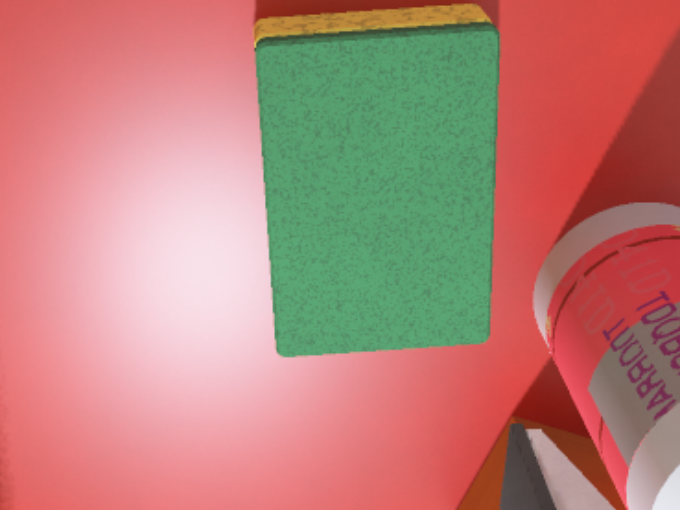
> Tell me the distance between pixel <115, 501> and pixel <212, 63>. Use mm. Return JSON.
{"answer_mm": 164}
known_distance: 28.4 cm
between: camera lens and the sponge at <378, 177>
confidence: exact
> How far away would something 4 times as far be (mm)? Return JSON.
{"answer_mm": 1136}
